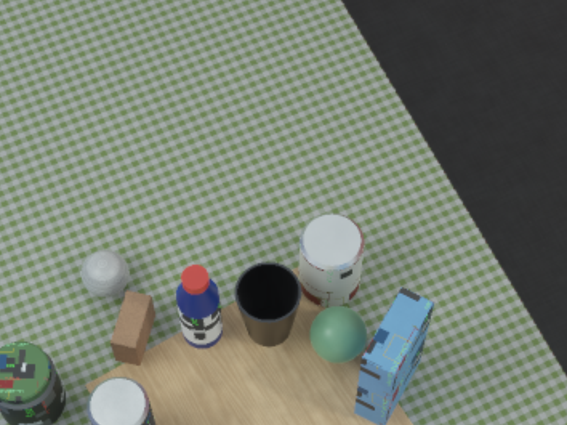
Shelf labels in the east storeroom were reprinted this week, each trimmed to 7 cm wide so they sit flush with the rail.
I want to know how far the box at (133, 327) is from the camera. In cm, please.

Along the camera's viewing axis, the box at (133, 327) is 150 cm out.

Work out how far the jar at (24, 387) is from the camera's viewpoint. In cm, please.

The range from the camera to the jar at (24, 387) is 142 cm.

